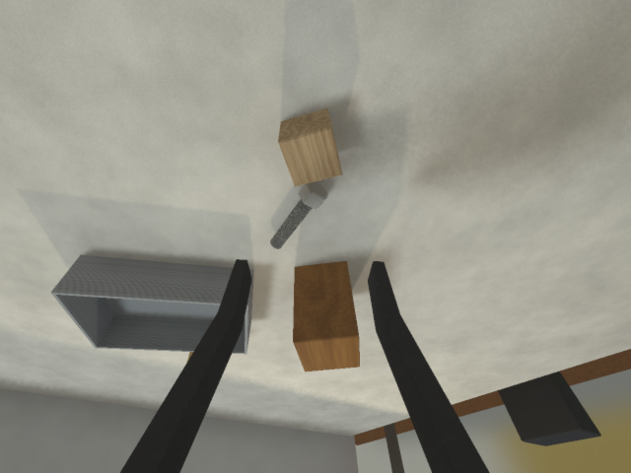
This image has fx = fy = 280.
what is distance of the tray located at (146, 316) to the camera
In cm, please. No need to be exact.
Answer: It's about 28 cm away.
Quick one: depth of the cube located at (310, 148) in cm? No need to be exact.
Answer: It's about 14 cm away.
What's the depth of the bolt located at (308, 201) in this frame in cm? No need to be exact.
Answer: I'd estimate 17 cm.
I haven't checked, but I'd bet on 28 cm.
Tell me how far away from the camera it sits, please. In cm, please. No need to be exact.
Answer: That's 17 cm.
